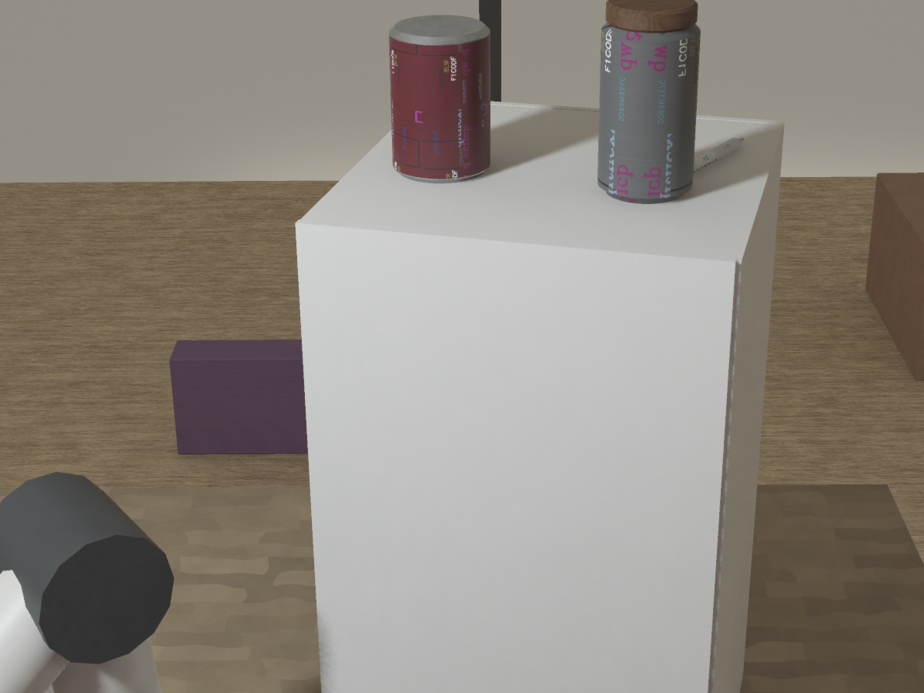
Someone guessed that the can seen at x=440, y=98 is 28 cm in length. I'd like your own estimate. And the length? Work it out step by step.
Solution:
Depth ≈ 121.8 cm
Edge pixels: (439, 15), (439, 182)
Apparent size = 182 - 15 = 167 px
Focal length ≈ 1650 px
True size = depth · apparent size / focal length = 121.8 · 167 / 1650 = 12.3 cm
